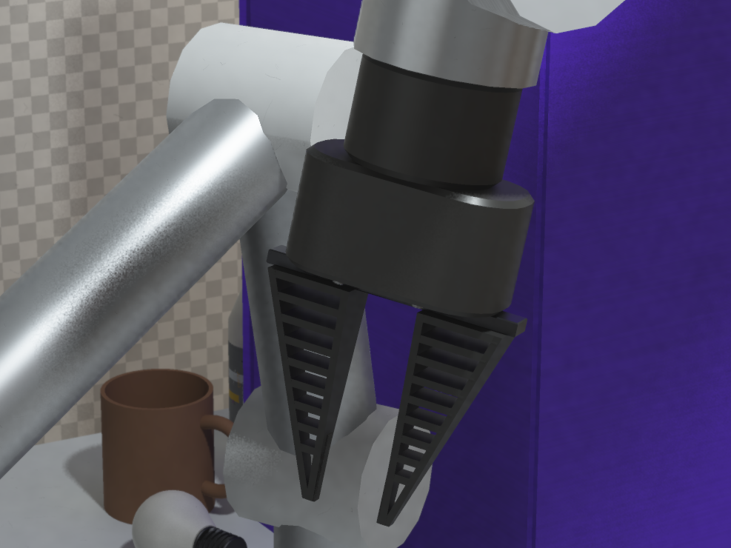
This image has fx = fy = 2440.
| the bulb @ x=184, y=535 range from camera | 157 centimeters |
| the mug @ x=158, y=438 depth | 164.5 centimeters |
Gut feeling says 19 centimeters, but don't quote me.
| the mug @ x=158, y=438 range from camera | 164.5 centimeters |
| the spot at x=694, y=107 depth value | 135.8 centimeters |
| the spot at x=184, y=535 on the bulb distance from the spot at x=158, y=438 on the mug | 9.7 centimeters |
